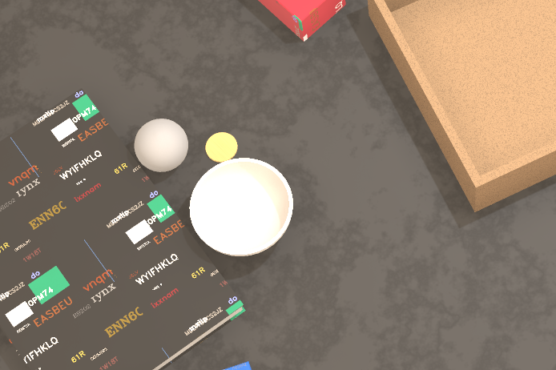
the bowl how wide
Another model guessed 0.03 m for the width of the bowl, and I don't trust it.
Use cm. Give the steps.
Depth ≈ 137.0 cm
Edge pixels: (190, 207), (292, 207)
Size in the image = 292 - 190 = 102 px
Focal length ≈ 1740 px
Physical size = depth × size in the image / focal length = 137.0 × 102 / 1740 = 8.0 cm
